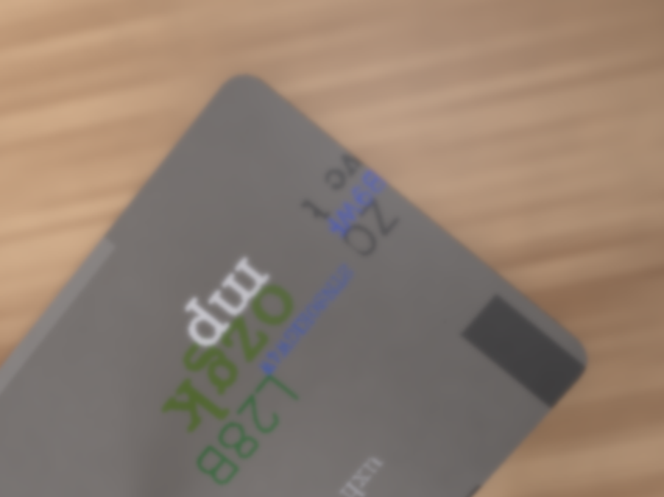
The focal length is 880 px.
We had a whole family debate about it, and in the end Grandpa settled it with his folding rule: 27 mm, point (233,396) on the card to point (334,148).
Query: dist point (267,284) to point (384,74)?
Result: 23 mm
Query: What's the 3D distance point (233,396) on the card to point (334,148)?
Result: 27 mm
